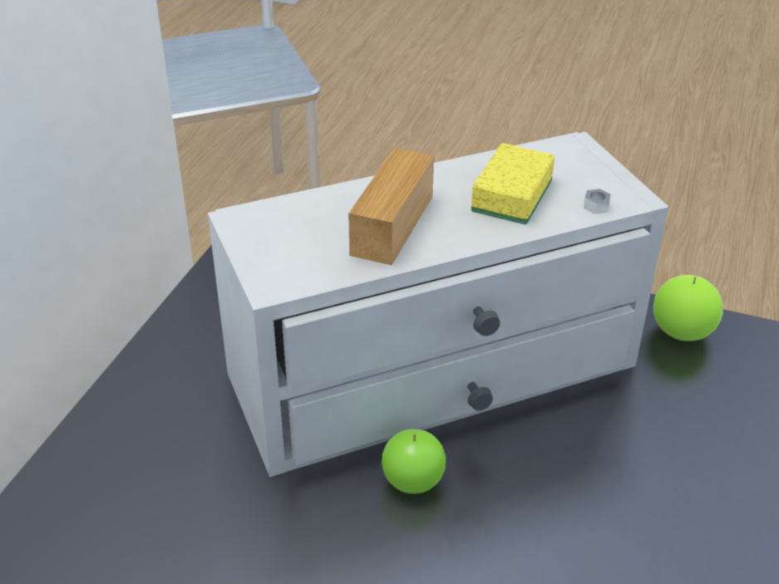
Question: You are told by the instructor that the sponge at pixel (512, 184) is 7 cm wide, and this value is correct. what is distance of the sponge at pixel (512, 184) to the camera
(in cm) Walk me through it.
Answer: Actual size = 7.0 cm (your figure)
Endpoints: (480, 175), (545, 191)
Size in pixels = √((545 - 480)² + (191 - 175)²) = 67 px
Focal length ≈ 1010 px
Distance = focal length · actual size / size in pixels = 1010 · 7.0 / 67 = 105.5 cm
